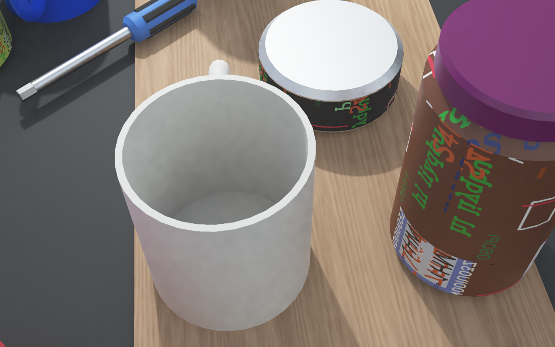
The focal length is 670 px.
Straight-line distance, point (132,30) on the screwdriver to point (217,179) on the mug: 13.5 cm.
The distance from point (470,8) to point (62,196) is 23.9 cm.
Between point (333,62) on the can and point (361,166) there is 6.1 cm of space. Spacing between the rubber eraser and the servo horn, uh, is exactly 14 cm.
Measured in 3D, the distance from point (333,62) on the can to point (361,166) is 6.1 cm.
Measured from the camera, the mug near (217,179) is 35.3 cm away.
